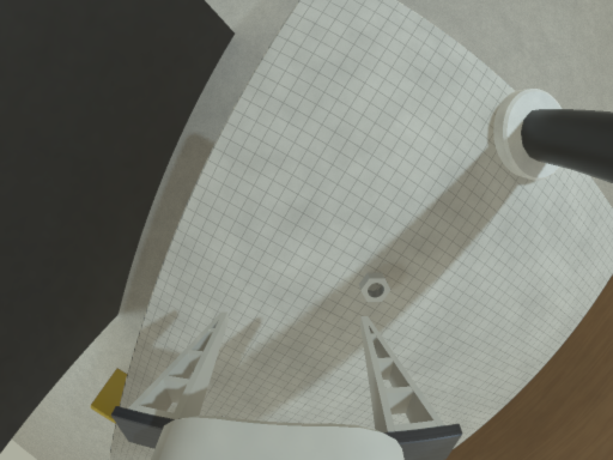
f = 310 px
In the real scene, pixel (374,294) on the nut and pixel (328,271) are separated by 5.1 cm, point to point.
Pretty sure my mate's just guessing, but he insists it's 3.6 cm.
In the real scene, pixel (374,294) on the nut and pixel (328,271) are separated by 5.1 cm, point to point.
